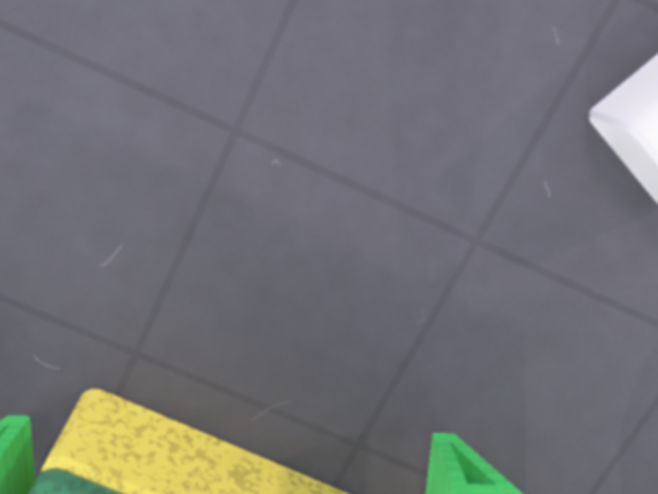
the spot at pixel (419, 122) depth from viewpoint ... 14 cm
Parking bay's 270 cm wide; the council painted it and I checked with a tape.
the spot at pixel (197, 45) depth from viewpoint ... 13 cm
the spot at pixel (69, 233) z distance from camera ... 14 cm
